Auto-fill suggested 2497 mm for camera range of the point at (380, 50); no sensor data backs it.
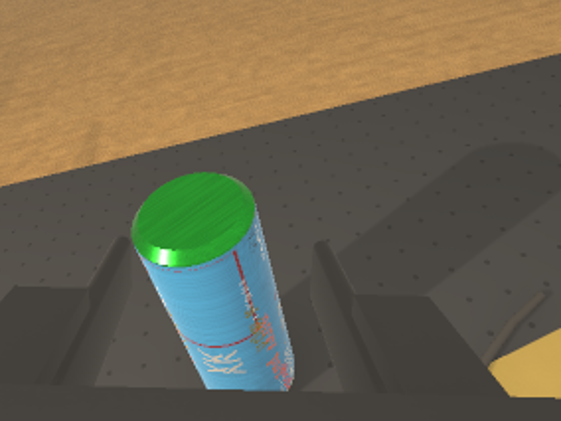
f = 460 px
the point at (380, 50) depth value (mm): 1852
